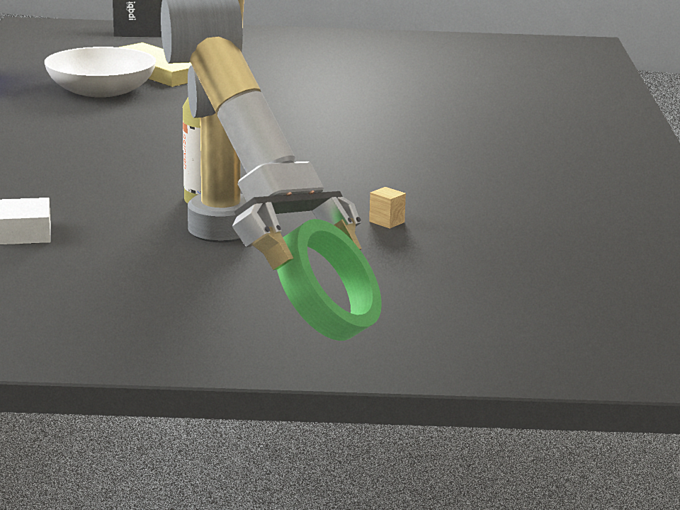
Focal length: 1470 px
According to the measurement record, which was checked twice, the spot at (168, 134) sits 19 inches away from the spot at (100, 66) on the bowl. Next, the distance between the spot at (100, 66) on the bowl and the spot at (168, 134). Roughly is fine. 19 inches
